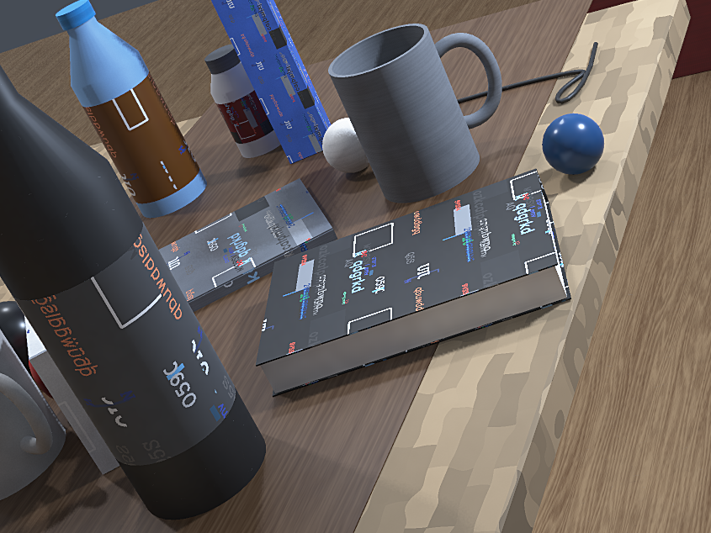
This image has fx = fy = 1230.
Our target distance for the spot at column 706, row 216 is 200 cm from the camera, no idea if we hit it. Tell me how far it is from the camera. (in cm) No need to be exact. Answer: 244 cm
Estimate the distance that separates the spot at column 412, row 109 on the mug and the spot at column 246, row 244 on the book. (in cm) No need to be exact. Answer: 16 cm
